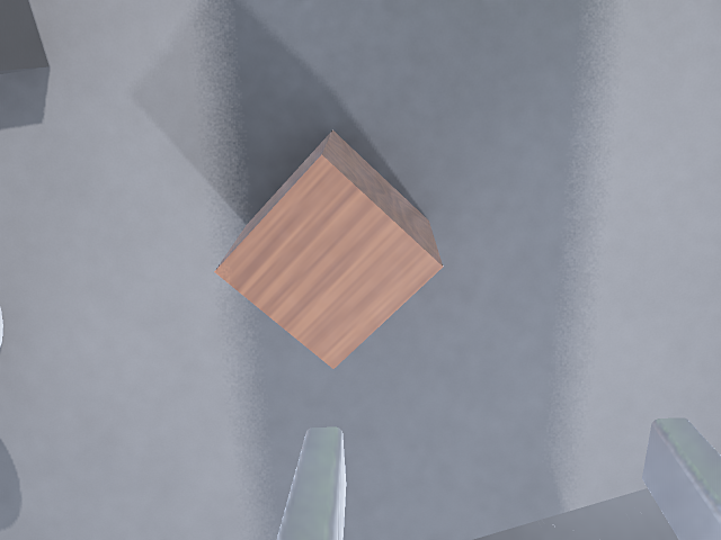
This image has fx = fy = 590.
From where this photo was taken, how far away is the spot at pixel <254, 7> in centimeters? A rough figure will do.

approx. 20 centimeters

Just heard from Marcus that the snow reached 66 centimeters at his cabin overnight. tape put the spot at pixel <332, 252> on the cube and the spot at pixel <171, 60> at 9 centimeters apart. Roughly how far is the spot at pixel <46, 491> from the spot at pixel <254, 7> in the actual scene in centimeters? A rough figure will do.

approx. 23 centimeters

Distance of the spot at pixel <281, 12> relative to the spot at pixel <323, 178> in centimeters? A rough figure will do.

approx. 7 centimeters

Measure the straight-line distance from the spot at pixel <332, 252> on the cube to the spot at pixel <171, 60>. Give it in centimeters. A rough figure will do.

9 centimeters

